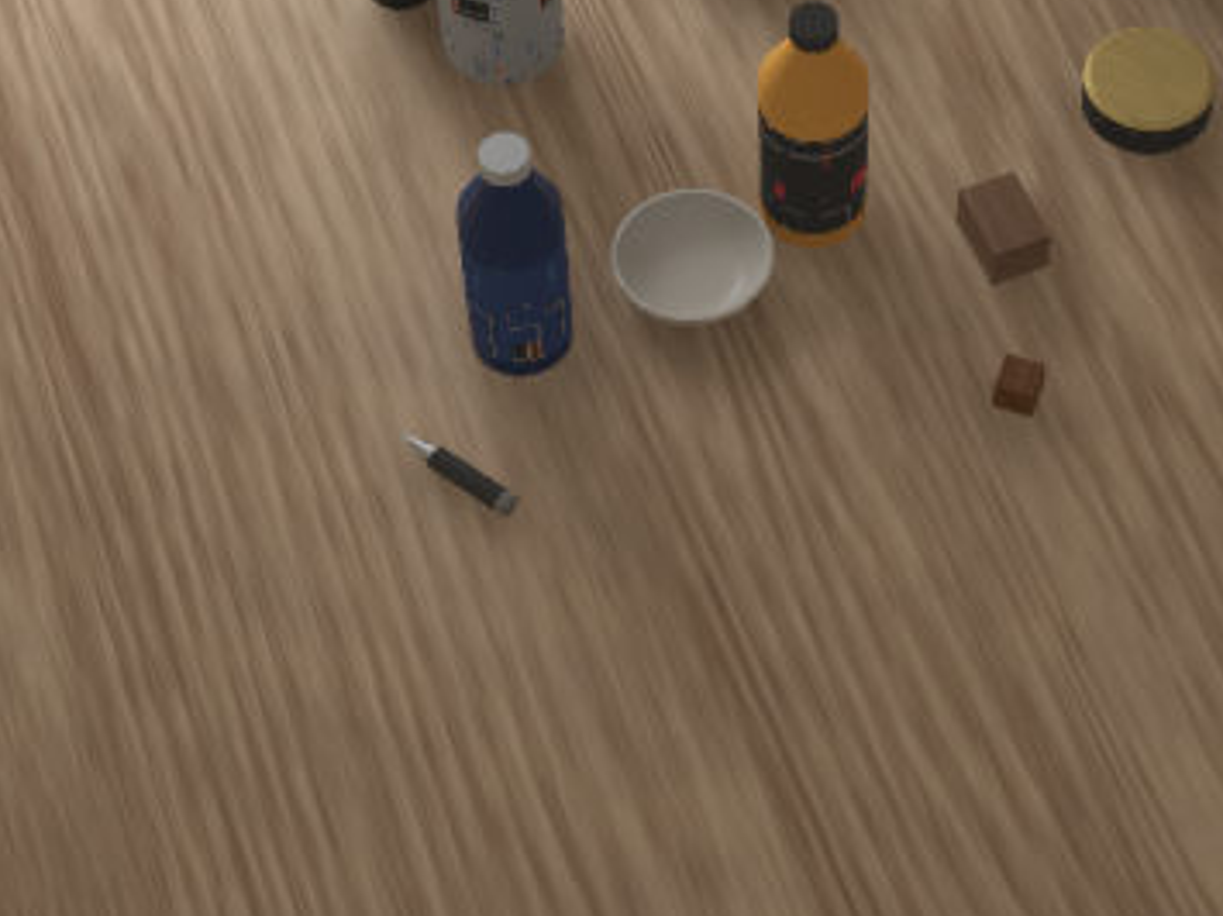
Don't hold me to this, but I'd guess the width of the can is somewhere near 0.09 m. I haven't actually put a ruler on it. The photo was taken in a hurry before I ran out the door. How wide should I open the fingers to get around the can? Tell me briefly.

Approximately 0.08 m.

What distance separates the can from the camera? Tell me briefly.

Approximately 2.39 m.

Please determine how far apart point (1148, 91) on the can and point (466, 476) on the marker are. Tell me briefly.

They're about 0.51 m apart.

